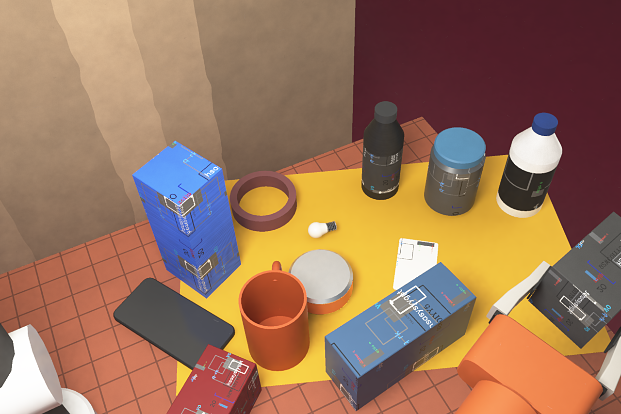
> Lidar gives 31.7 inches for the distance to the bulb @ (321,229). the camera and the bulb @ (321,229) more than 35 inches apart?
no
